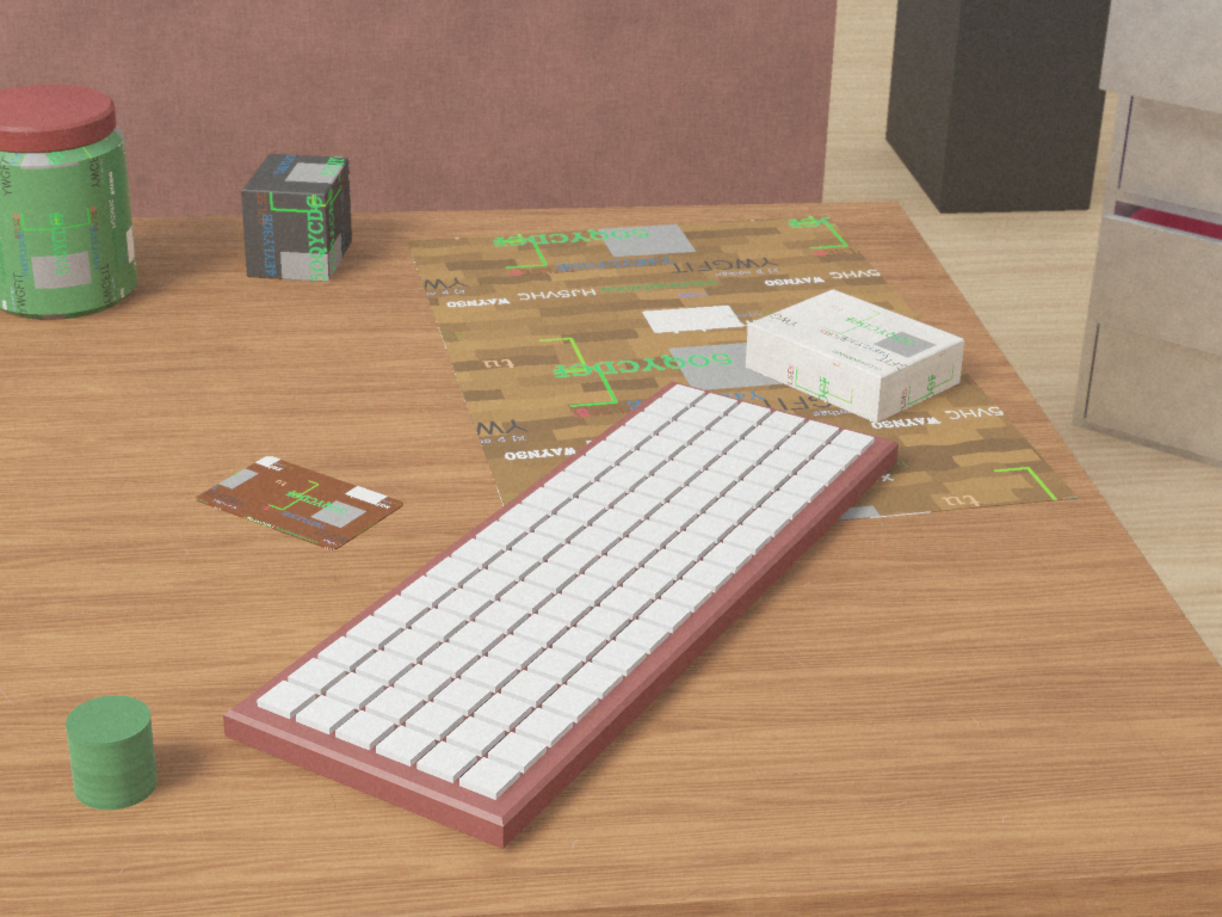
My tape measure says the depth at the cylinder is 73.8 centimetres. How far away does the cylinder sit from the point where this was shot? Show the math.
Depth = 73.8 cm (as stated)
There's nothing to calculate: the depth is 73.8 cm.
